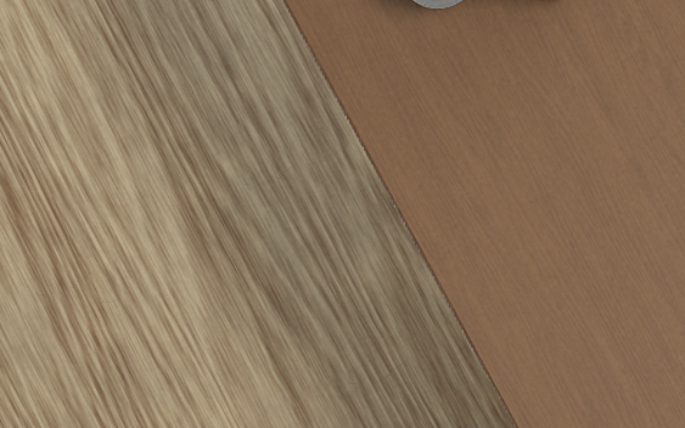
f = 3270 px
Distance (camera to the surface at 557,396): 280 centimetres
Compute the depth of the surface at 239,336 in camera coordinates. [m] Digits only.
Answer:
3.51
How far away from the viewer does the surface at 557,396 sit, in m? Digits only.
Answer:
2.8
